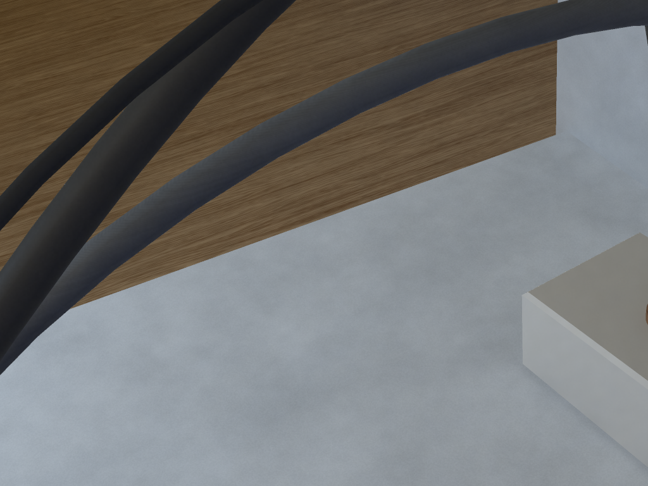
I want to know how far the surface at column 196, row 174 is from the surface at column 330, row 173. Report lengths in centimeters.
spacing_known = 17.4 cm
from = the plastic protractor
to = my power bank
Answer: 165.8 cm
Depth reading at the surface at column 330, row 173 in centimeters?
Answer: 190.7 cm
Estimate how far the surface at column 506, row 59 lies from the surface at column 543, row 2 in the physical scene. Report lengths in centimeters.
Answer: 30.5 cm
